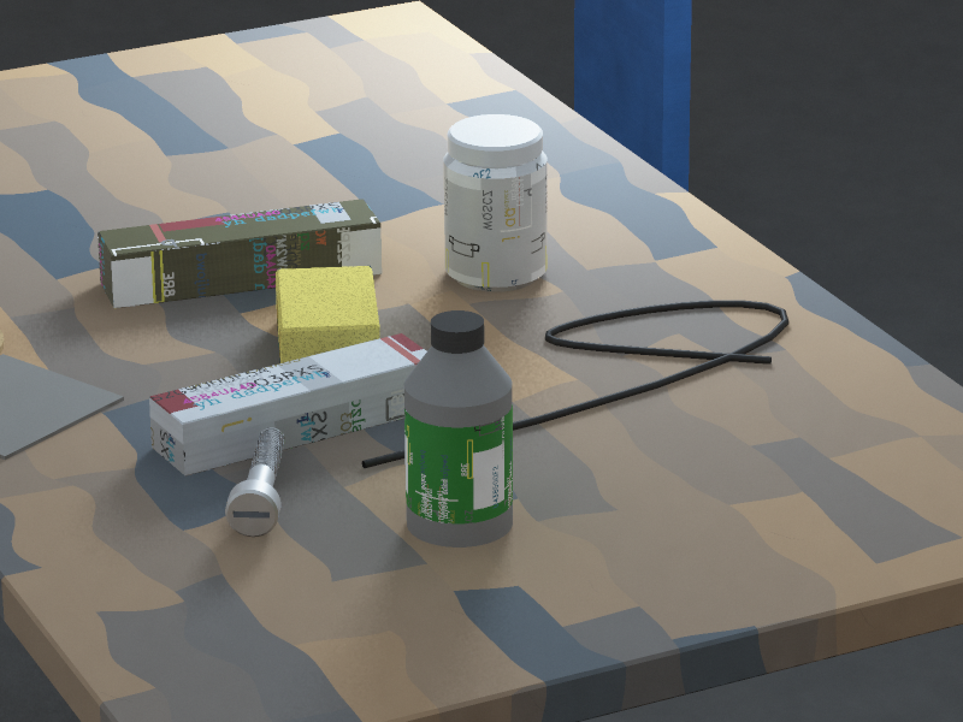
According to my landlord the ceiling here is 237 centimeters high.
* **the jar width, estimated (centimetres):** 7
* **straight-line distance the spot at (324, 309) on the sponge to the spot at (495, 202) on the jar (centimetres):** 15
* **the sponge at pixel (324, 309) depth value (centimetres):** 235
